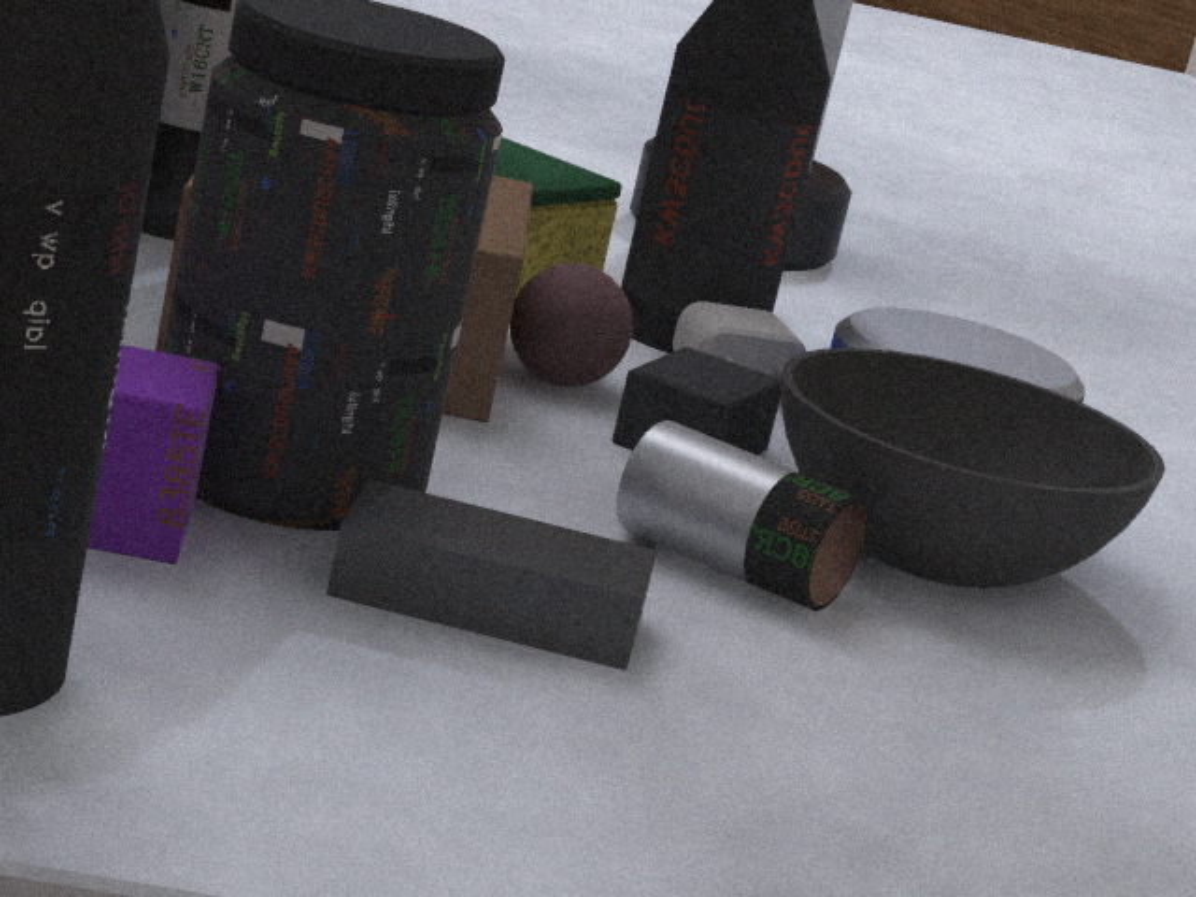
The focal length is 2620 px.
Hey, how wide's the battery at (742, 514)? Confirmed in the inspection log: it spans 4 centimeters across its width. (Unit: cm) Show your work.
True size = 4.0 cm, as given
So the width is 4.0 cm.
